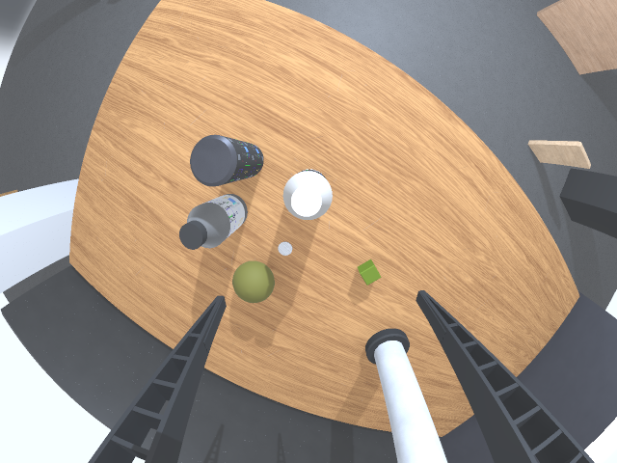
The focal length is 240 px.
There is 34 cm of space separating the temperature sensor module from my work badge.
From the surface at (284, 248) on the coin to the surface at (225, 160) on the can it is 19.5 cm.
